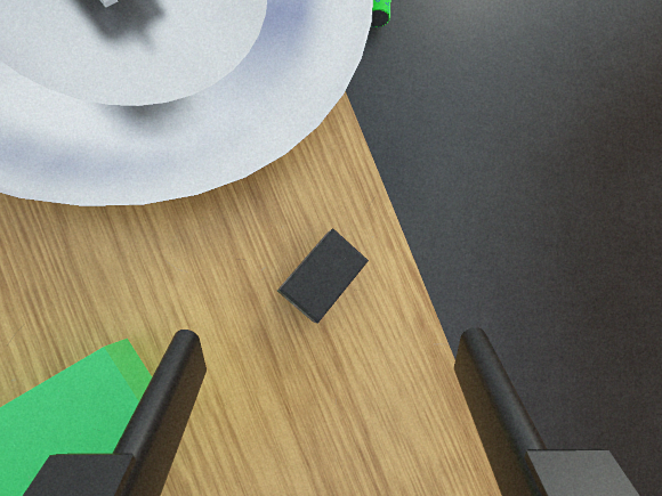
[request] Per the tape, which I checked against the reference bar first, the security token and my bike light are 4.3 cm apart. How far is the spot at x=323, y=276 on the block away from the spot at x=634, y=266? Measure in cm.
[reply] 21.6
